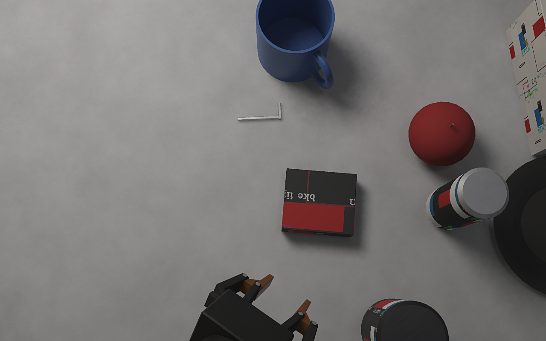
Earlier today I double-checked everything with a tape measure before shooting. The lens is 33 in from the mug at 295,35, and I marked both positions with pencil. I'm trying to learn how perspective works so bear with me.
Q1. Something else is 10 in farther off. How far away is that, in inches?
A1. 43 in

